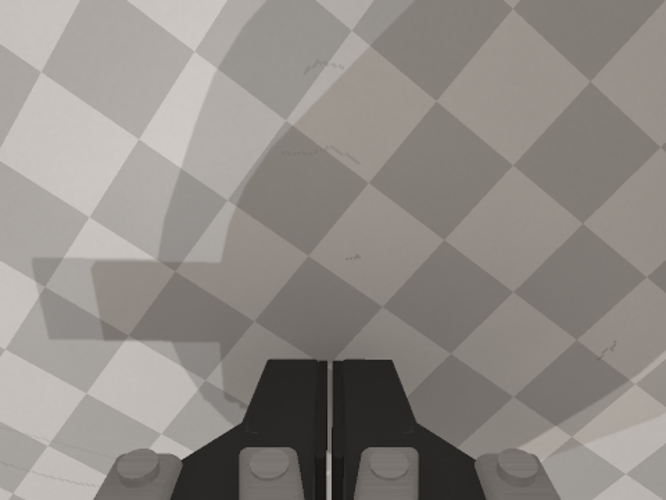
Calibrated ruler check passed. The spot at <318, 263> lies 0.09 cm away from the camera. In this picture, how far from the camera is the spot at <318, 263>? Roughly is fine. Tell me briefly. Roughly 0.09 metres. The 0.09 cm figure must have the wrong number or unit.
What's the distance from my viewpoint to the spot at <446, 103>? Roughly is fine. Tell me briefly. Its depth is about 0.08 metres.
